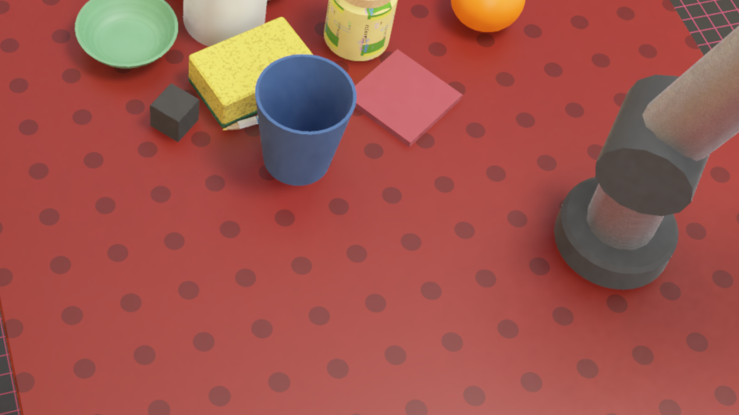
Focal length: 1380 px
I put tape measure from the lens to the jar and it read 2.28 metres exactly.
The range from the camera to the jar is 2.28 metres.
